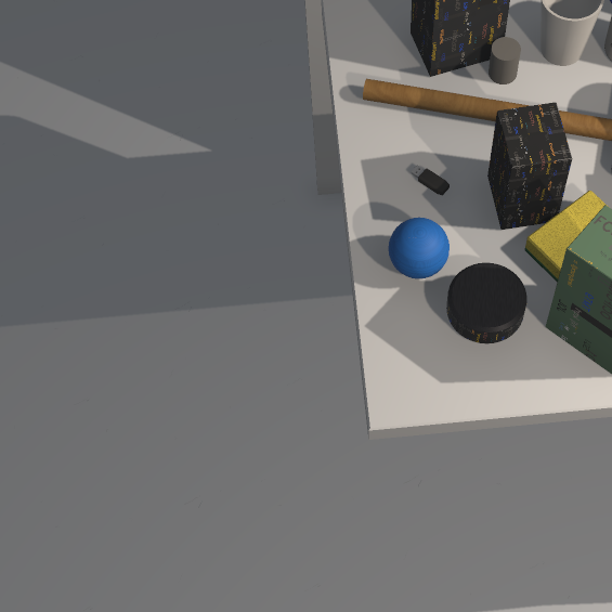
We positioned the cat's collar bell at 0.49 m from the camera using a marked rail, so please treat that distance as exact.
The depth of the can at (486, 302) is 1.4 m.
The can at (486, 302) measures 0.08 m across.
